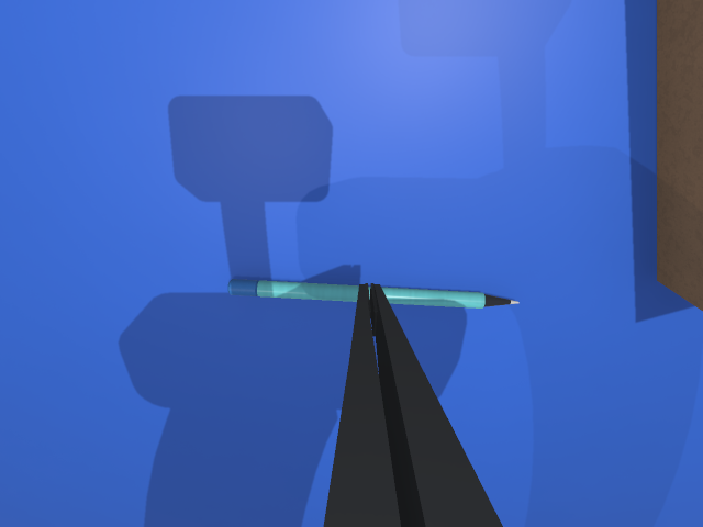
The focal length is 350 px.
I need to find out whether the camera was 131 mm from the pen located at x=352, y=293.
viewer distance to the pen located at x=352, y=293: 169 mm
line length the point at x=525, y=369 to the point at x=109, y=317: 230 mm
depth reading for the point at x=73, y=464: 244 mm
